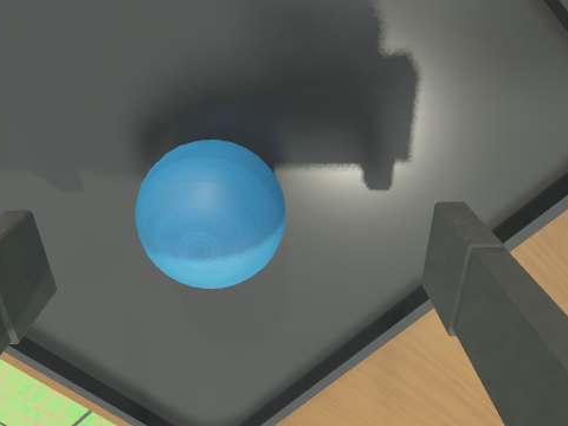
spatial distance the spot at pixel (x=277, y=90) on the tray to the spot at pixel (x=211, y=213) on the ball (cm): 4.9
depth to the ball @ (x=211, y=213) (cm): 10.1
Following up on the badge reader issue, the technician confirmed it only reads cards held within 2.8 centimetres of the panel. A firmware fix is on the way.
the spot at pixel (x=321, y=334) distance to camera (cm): 16.8
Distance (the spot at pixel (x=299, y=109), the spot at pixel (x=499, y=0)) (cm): 6.2
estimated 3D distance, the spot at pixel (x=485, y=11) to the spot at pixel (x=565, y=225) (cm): 8.1
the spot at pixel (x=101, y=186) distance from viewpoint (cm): 14.1
